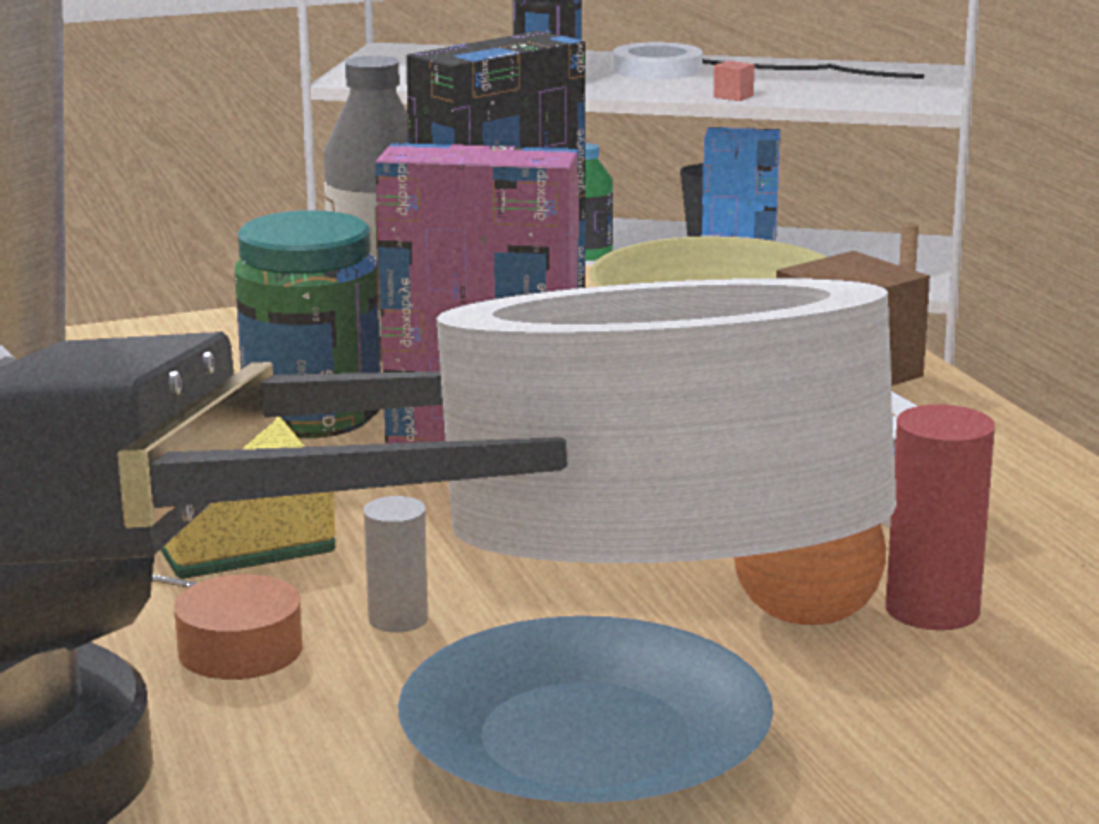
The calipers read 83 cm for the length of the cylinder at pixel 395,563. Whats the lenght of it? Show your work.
83 cm can't be right, so I'll go by the picture.
Distance ≈ 87.5 cm
Endpoints: (394, 496), (398, 630)
Apparent span = √((398 - 394)² + (630 - 496)²) = 134 px
Focal length ≈ 2080 px
True span = distance × apparent span / focal length = 87.5 × 134 / 2080 = 5.6 cm
